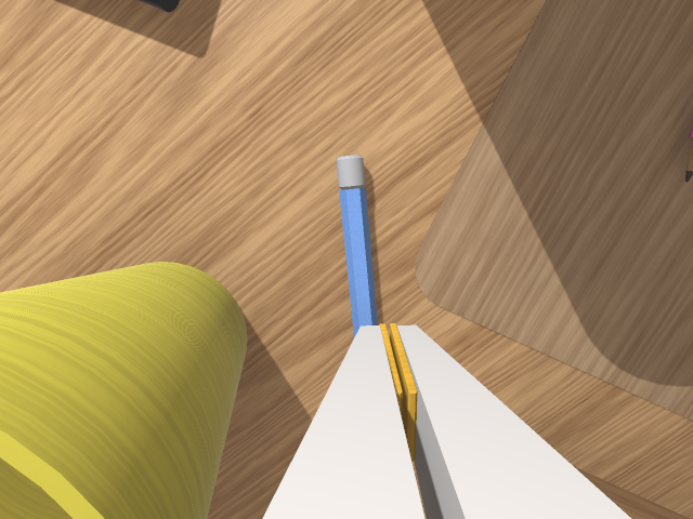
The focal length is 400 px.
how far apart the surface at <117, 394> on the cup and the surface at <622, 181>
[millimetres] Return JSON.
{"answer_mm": 161}
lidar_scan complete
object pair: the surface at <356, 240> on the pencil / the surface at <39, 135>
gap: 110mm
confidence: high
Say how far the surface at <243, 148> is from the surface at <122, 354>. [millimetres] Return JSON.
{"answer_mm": 84}
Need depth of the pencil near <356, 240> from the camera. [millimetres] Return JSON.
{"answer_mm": 133}
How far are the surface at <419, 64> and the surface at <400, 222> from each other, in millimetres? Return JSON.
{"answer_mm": 51}
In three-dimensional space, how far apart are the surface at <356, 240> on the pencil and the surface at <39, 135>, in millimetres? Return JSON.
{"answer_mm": 110}
